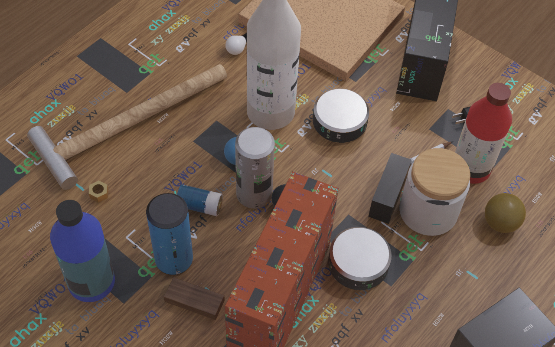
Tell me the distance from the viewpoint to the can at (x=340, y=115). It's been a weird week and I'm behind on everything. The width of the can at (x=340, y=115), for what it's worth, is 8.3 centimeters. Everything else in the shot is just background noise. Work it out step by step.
Physical size = 8.3 cm (given)
Edges: (313, 111), (367, 119)
Apparent size = sqrt((367 - 313)^2 + (119 - 111)^2) = 55 px
Focal length ≈ 880 px
Distance from the camera = focal length * physical size / apparent size = 880 * 8.3 / 55 = 132.8 cm
